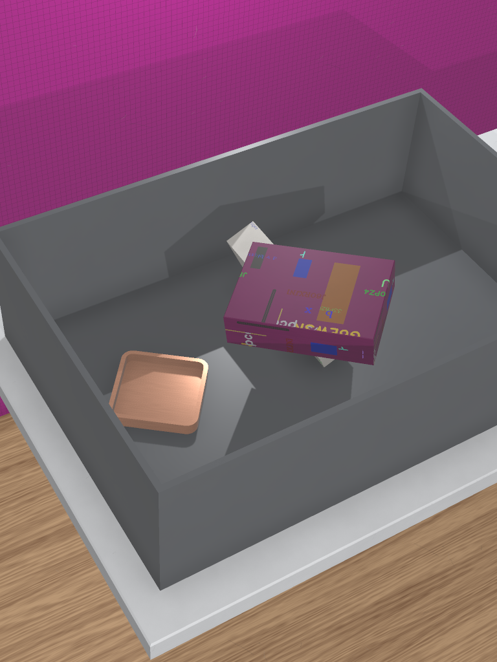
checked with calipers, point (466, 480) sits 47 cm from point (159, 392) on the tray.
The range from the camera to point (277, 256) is 163.4 cm.
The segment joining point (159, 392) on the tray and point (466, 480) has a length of 47 cm.
